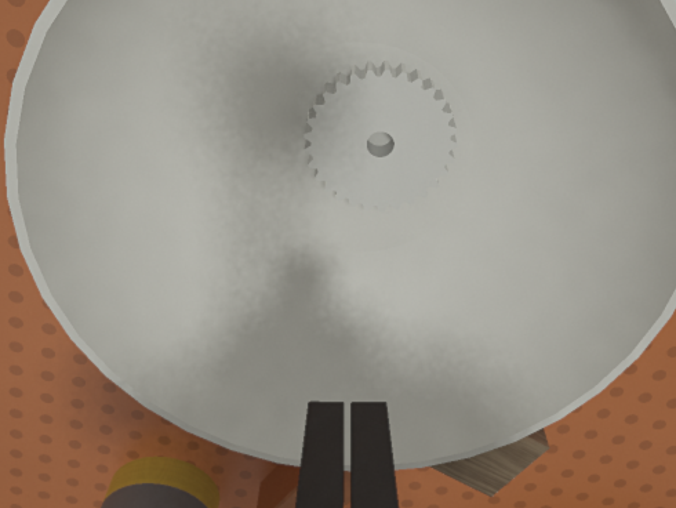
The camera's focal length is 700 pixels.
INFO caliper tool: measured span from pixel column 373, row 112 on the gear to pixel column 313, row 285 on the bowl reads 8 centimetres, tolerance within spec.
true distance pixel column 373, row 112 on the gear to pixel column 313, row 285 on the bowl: 8 centimetres
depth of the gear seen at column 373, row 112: 23.5 centimetres
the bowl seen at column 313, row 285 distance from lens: 28.3 centimetres
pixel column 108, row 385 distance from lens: 32.6 centimetres
